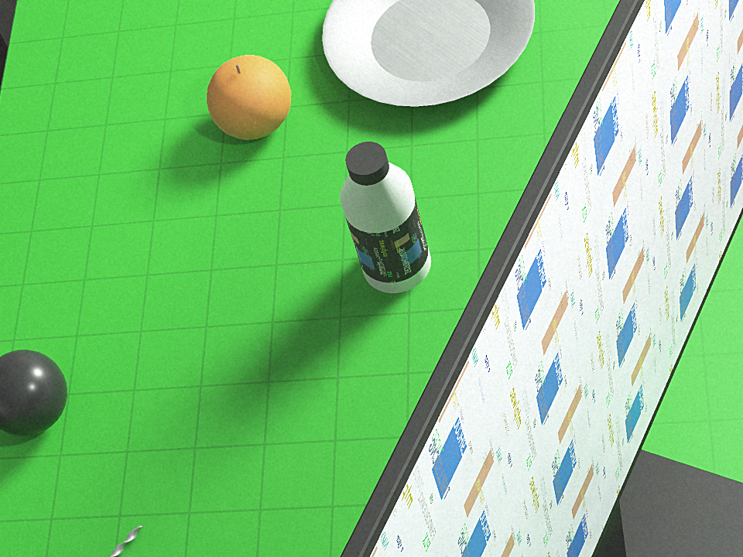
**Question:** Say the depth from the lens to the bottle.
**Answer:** Roughly 1.26 m from the viewpoint.

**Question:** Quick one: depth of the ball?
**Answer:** About 1.29 m.

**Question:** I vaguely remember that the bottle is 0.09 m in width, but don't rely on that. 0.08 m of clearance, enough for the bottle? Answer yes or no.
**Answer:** Yes.

